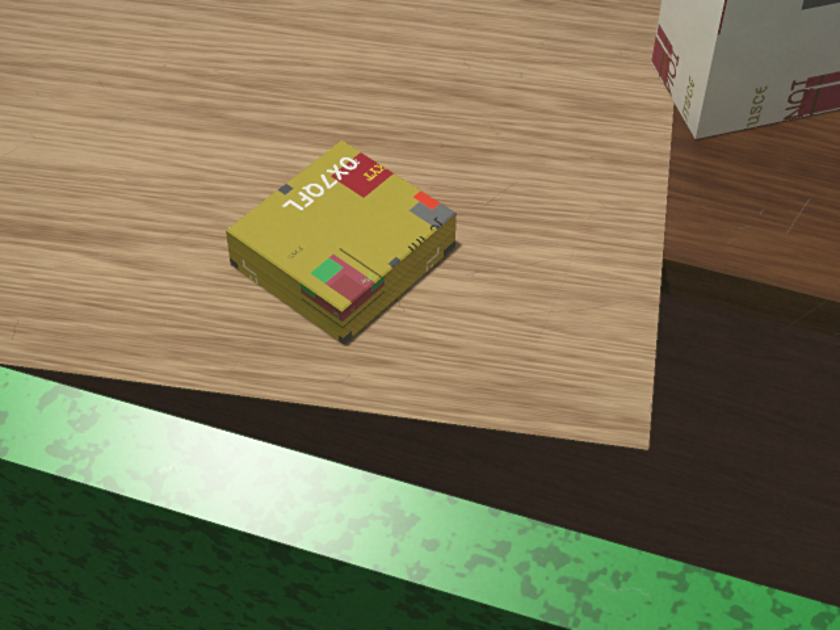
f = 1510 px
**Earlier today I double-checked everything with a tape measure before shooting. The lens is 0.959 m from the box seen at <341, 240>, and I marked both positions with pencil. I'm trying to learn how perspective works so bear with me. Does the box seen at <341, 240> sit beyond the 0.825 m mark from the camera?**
Yes.

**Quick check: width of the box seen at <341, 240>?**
0.114 m wide.

